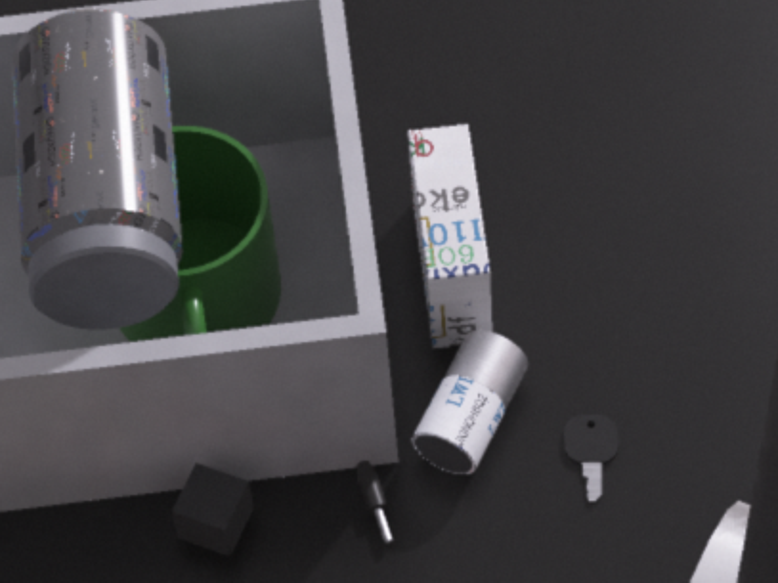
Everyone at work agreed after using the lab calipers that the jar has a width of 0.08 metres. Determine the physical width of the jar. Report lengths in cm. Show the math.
Physical size = 8.0 cm (as stated)
Answer: 8.0 cm
